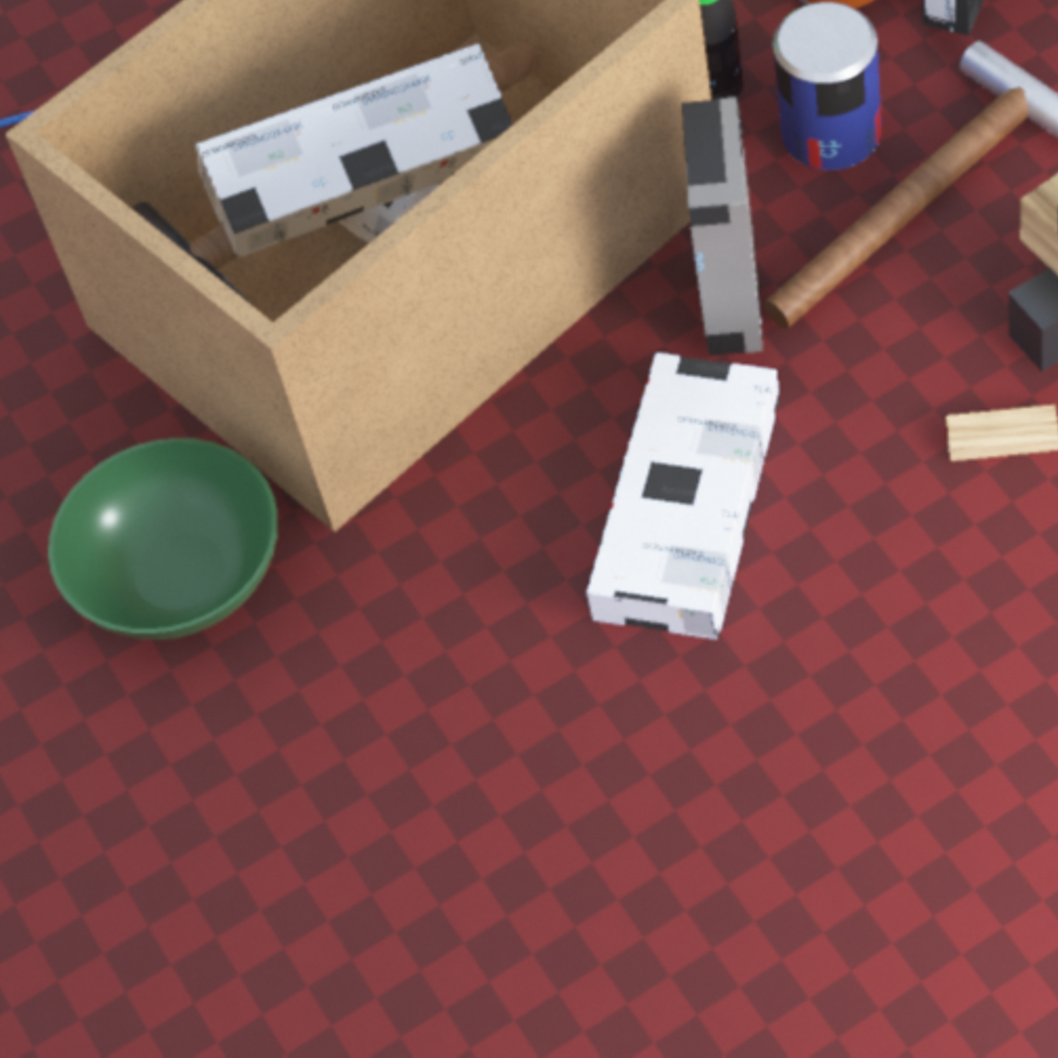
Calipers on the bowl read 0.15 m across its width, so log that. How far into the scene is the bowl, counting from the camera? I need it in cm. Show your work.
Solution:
Actual size ≈ 15.0 cm (as stated)
Edge pixels: (85, 617), (244, 458)
Size in pixels = sqrt((244 - 85)^2 + (617 - 458)^2) = 225 px
Focal length ≈ 3040 px
Depth = focal length * actual size / size in pixels = 3040 * 15.0 / 225 = 202.7 cm
